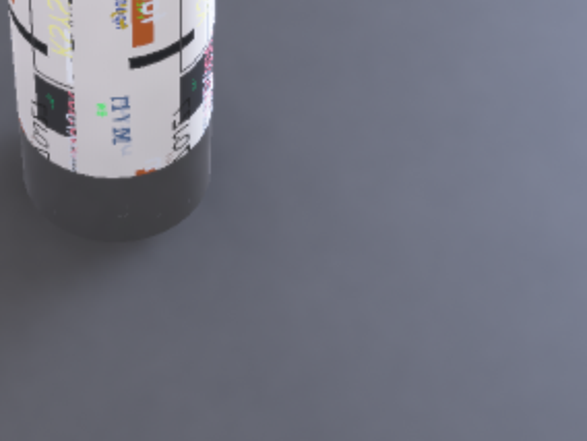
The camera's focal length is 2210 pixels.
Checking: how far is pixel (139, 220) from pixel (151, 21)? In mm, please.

110 millimeters

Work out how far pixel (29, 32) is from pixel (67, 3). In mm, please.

31 millimeters

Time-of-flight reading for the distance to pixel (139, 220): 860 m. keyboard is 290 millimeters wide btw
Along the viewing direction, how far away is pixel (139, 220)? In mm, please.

About 860 millimeters, going by the photo. Is 860 m a typo?

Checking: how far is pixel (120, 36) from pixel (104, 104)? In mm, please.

37 millimeters

